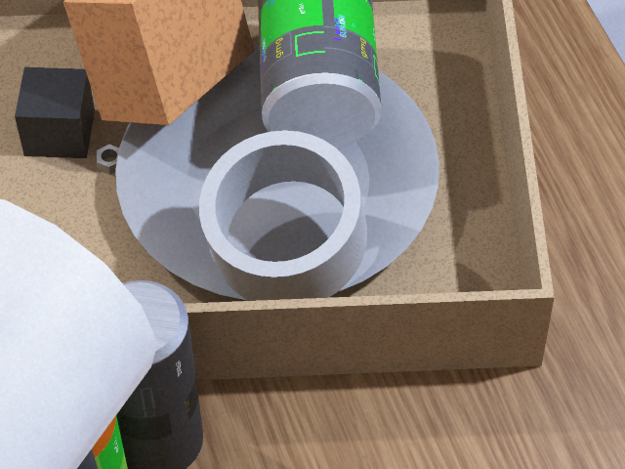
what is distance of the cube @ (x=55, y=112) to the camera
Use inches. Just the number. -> 43.6
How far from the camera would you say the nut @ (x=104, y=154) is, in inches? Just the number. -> 44.6
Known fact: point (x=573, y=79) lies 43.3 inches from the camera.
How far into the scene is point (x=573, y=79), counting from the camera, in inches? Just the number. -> 43.3
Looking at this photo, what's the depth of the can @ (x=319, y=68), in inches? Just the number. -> 38.9
